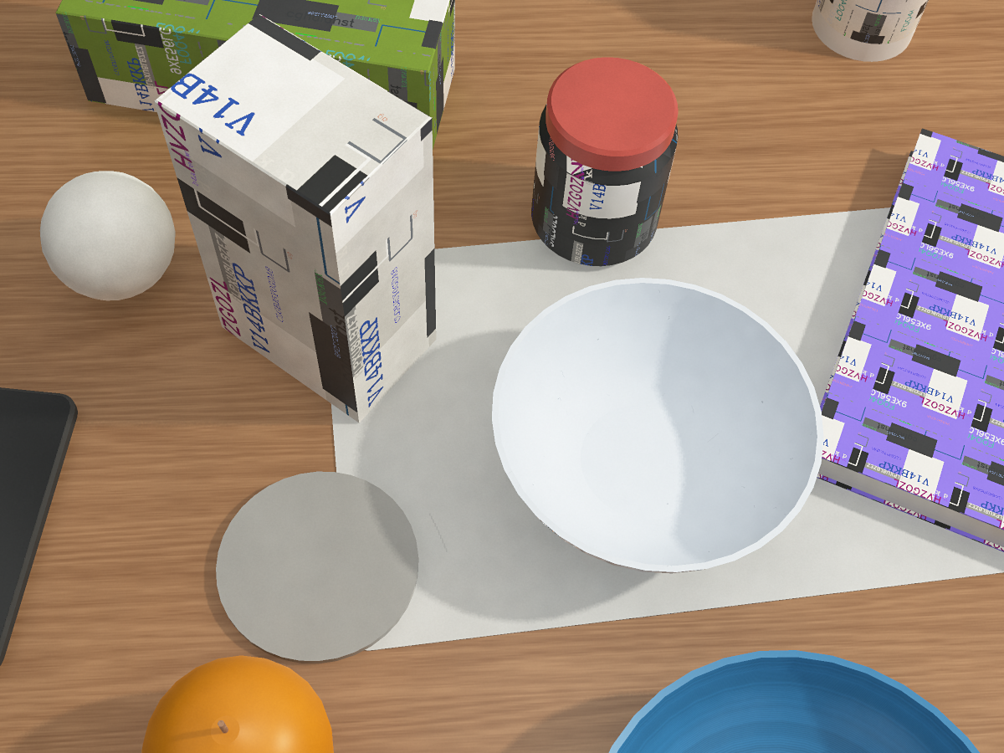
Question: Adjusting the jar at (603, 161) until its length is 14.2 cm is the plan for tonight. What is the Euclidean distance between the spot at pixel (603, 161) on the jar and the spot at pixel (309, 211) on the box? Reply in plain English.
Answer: The distance from the spot at pixel (603, 161) on the jar to the spot at pixel (309, 211) on the box is 17.6 cm.

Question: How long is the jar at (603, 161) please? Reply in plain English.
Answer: The overall length of the jar at (603, 161) works out to 11 cm.

